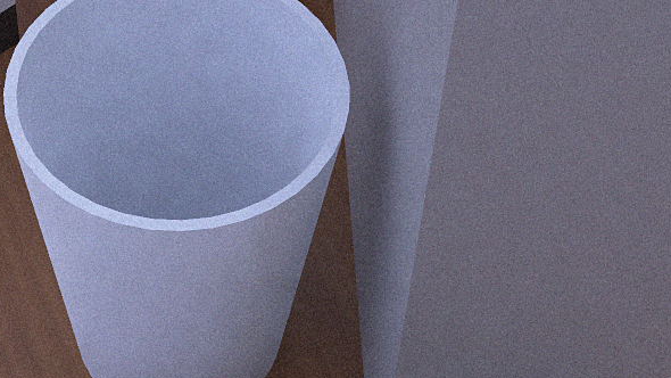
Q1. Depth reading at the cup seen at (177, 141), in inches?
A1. 19.8

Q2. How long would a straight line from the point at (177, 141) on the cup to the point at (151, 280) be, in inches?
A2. 3

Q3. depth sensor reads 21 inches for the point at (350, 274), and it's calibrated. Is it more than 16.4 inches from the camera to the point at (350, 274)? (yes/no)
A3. yes

